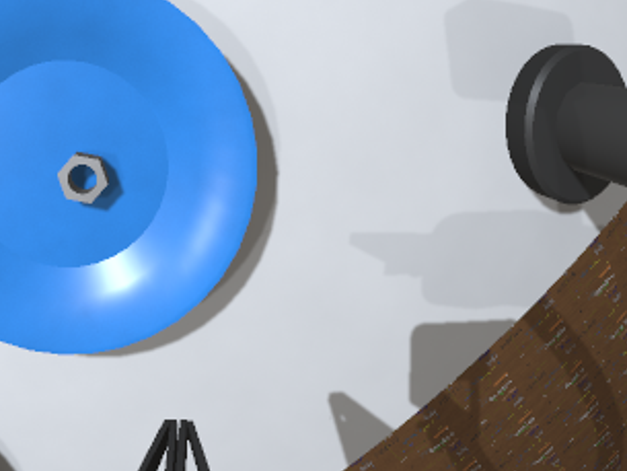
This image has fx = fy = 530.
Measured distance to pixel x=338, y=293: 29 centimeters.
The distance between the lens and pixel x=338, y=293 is 29 centimeters.
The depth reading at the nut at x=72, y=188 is 22 centimeters.
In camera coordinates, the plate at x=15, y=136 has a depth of 21.2 centimeters.
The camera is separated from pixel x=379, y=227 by 28.5 centimeters.
